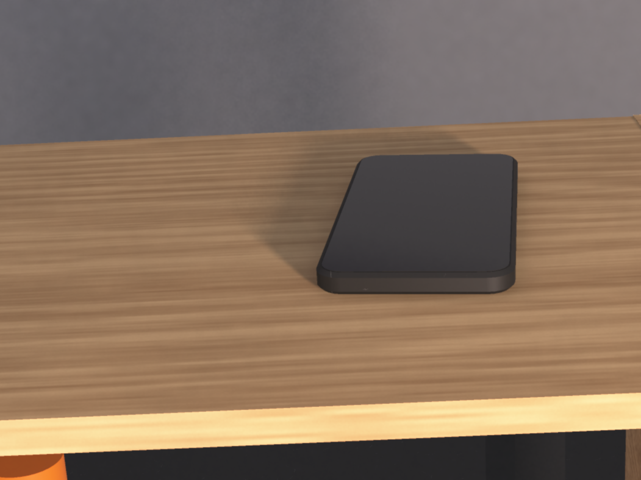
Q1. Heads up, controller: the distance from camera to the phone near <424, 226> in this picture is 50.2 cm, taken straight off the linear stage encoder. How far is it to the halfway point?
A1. 25.1 cm

